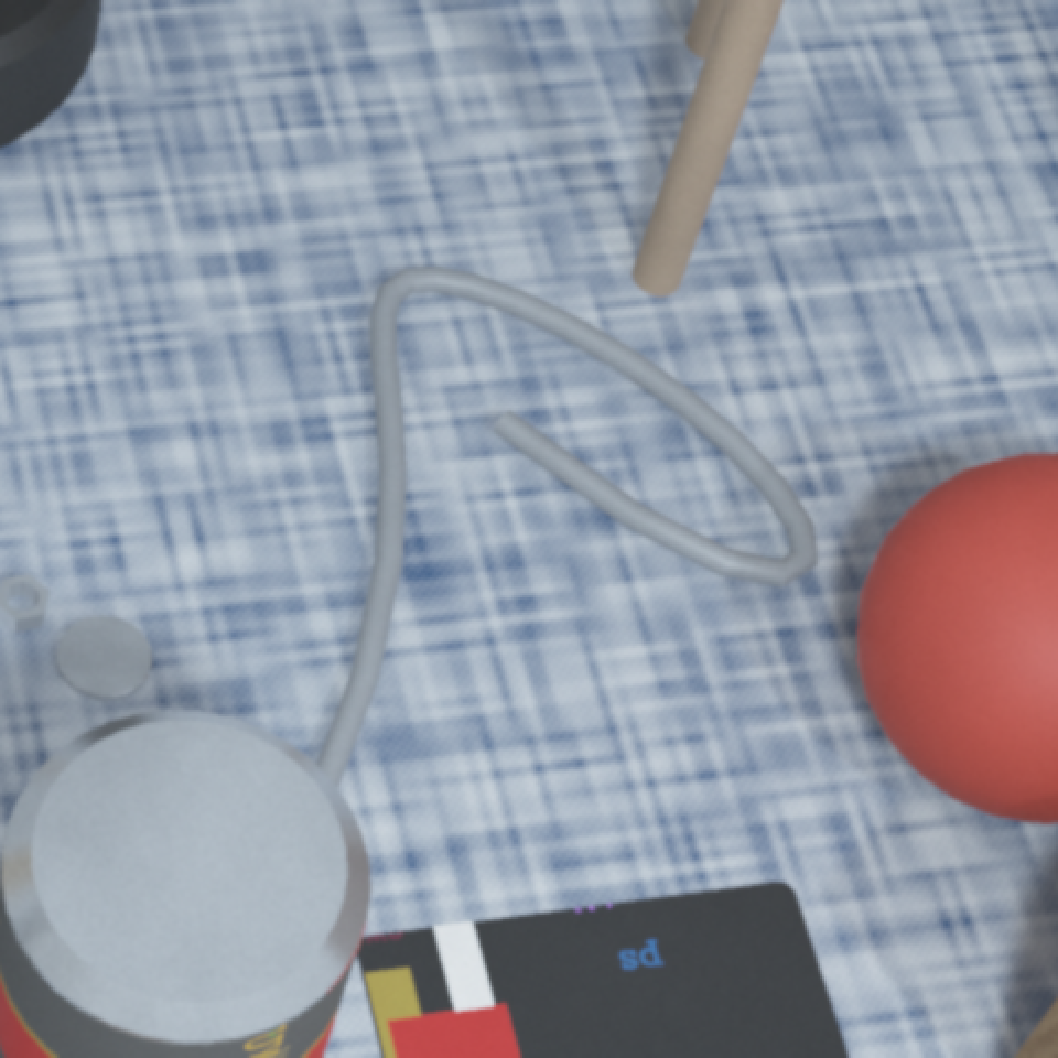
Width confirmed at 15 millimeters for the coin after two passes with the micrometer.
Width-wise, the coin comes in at 15 millimeters.
